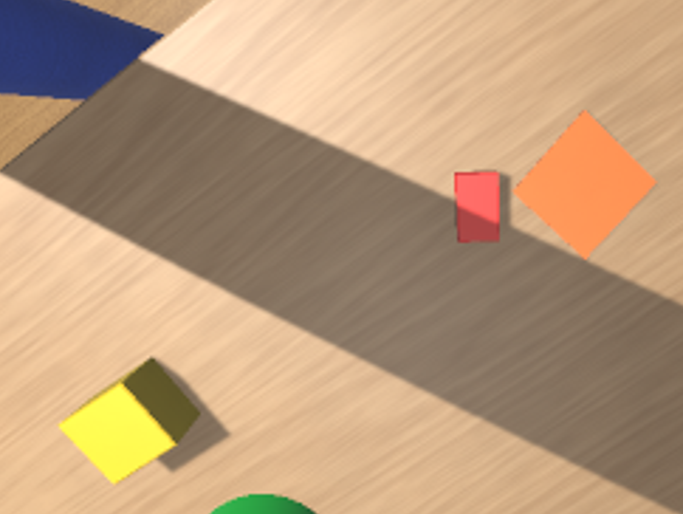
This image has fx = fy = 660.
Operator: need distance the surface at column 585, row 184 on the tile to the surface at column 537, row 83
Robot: ~7 centimeters
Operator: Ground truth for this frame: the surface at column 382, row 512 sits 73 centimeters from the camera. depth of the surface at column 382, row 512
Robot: 73 centimeters
